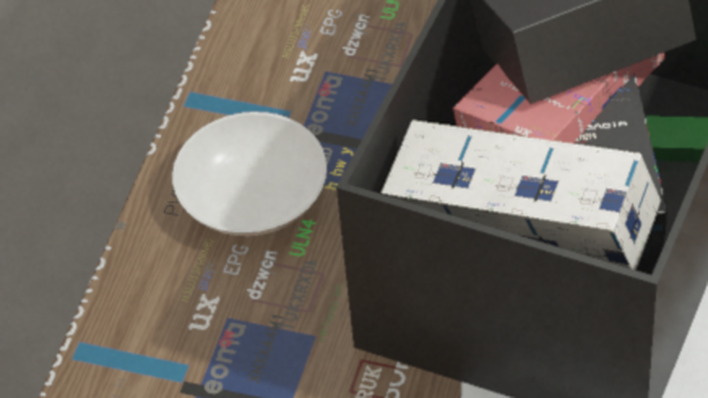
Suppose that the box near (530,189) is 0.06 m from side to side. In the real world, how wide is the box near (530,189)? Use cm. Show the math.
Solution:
Real size: about 6.0 cm, as given
No estimate is needed, so the answer is 6.0 cm.
